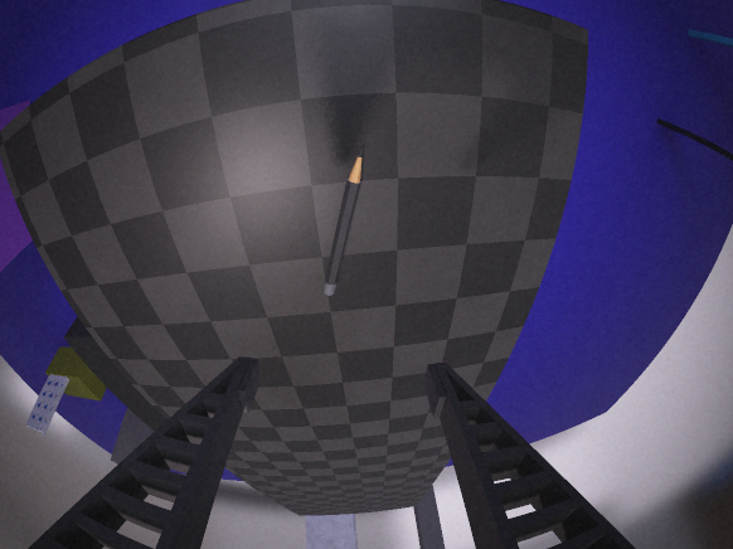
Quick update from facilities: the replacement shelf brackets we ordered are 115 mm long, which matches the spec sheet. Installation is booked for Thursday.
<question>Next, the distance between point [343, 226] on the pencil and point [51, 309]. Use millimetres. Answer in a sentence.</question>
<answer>Between point [343, 226] on the pencil and point [51, 309], the distance is 2545 mm.</answer>
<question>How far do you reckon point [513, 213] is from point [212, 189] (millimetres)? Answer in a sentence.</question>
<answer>Point [513, 213] and point [212, 189] are 230 mm apart.</answer>
